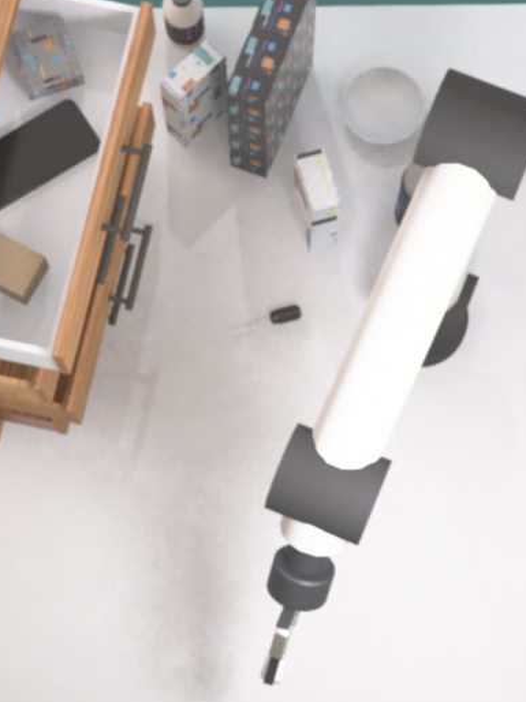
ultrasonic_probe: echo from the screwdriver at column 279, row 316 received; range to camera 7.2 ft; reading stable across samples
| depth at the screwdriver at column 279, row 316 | 7.2 ft. |
